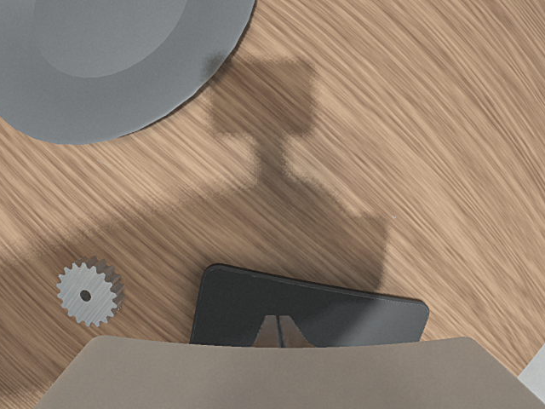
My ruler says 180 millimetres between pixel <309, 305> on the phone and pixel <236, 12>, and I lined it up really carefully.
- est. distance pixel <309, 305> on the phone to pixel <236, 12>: 180 millimetres
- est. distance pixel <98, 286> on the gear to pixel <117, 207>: 51 millimetres
